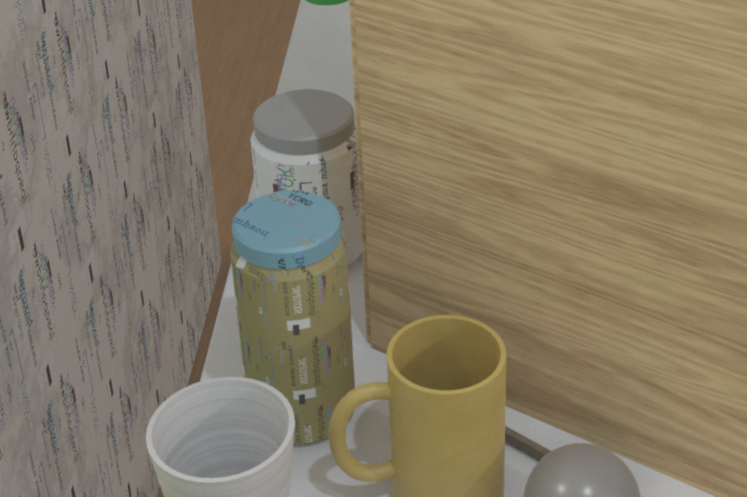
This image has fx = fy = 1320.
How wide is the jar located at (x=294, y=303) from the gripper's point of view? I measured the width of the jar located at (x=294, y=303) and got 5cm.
5cm wide.

